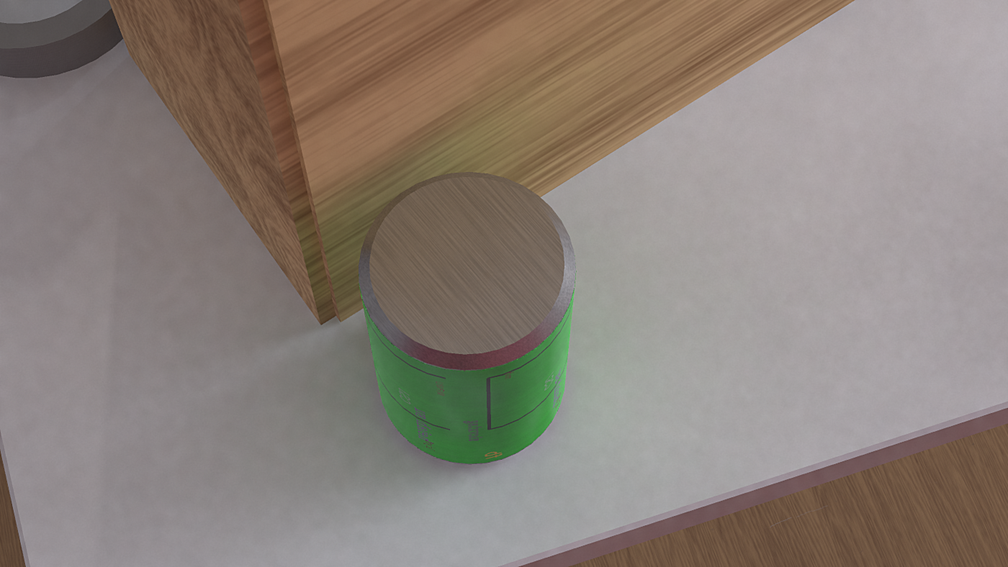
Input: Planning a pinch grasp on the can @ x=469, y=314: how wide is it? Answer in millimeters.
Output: 69 millimetres
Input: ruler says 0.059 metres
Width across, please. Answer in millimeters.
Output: 59 millimetres
